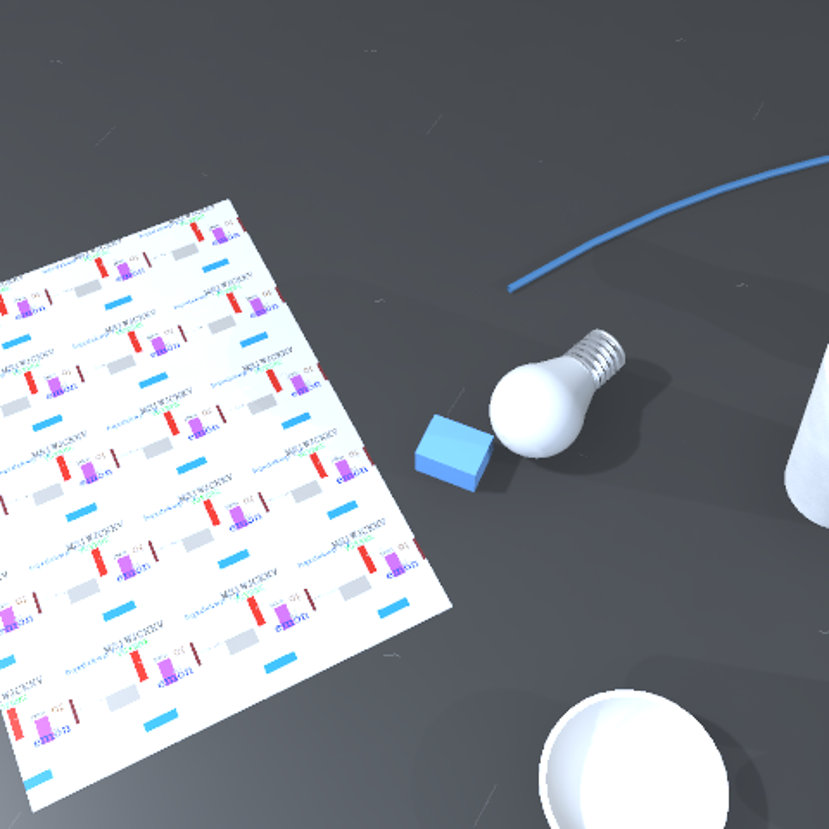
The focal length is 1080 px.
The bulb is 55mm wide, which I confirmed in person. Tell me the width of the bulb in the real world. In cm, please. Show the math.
True size: about 5.5 cm (given)
There's nothing to calculate: the width is 5.5 cm.
